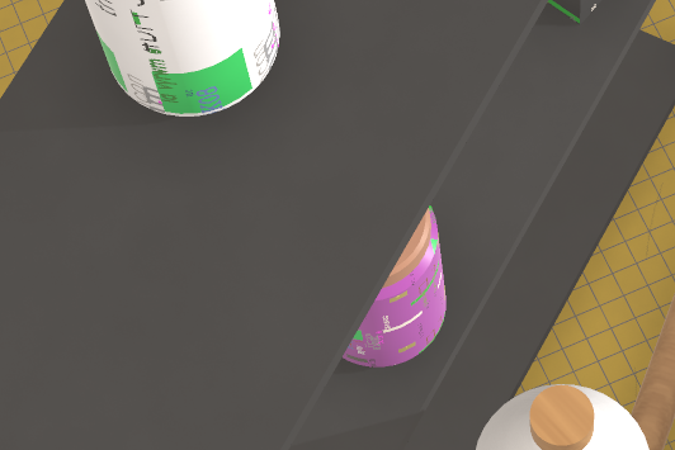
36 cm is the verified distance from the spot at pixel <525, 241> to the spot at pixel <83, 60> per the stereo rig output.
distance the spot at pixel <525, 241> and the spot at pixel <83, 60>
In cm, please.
36
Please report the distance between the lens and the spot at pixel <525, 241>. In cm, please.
117.1
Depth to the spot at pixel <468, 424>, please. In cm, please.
113.6
